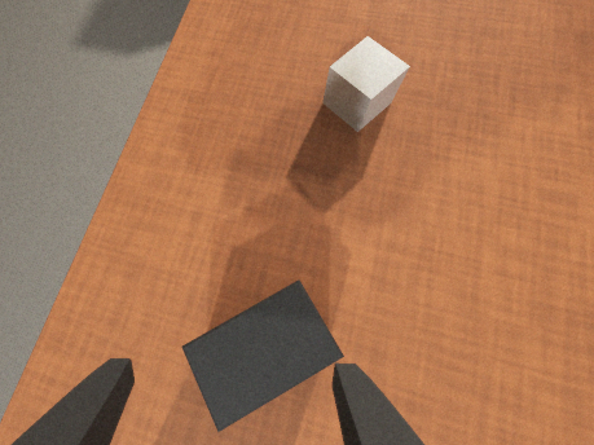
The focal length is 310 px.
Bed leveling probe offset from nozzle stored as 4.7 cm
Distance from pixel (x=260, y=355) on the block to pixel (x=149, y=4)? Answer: 187.4 cm
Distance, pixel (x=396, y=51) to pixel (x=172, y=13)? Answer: 160.2 cm
